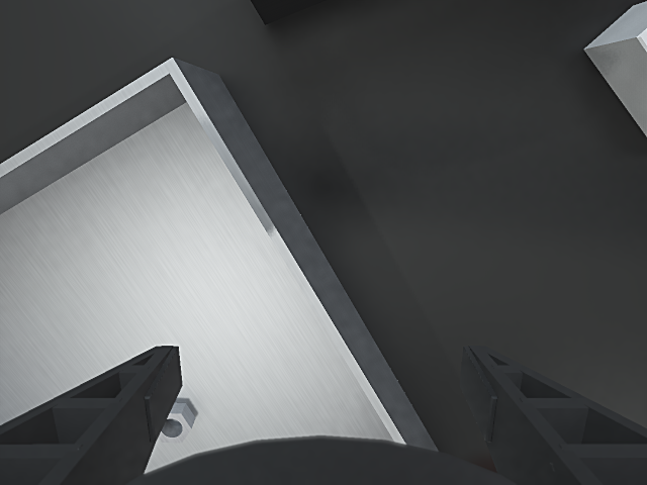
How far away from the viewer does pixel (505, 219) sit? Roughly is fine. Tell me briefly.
Approximately 10 inches.
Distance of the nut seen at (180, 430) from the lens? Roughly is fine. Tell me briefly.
The depth is 11 inches.
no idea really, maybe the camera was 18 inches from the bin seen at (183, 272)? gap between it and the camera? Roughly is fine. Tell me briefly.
It's about 10 inches away.
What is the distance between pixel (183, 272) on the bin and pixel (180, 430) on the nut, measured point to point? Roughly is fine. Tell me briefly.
It's about 4 inches.
